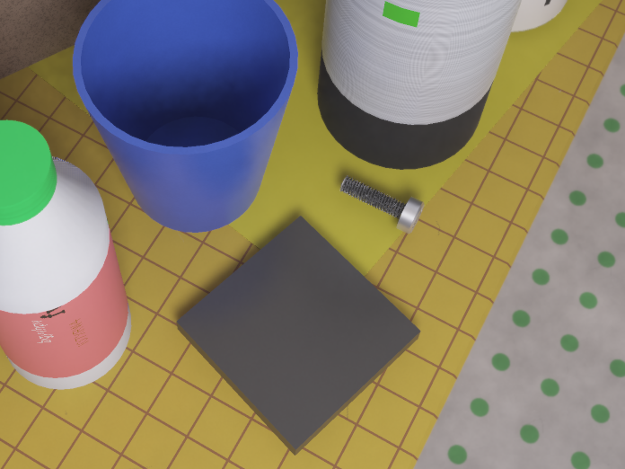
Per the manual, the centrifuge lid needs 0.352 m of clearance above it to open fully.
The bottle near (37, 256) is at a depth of 0.357 m.
